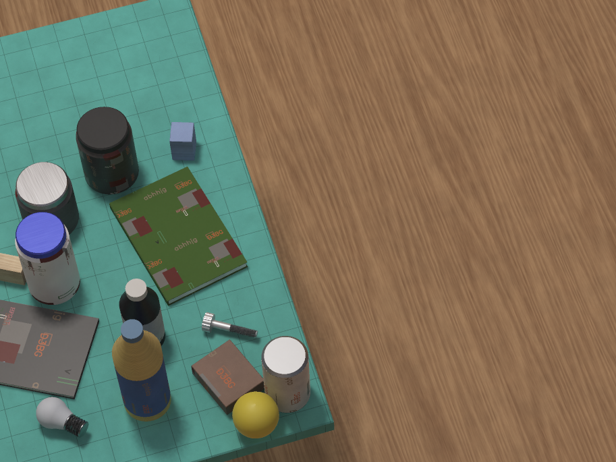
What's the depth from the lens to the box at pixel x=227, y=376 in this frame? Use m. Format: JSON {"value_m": 2.81}
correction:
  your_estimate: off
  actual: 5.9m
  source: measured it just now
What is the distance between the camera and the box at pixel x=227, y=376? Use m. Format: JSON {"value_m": 5.9}
